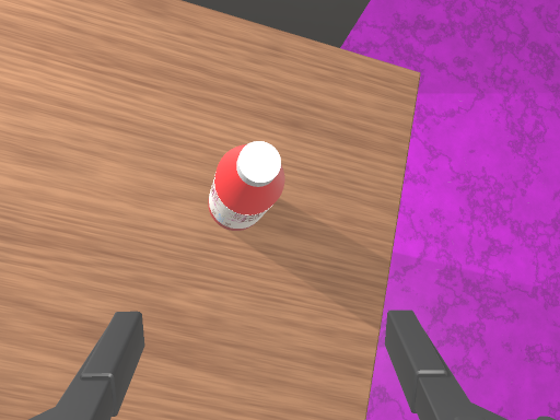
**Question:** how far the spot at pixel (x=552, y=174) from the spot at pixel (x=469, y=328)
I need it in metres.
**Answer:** 0.527

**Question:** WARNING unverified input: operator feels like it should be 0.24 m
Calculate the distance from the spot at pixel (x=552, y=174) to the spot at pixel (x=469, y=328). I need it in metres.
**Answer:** 0.527

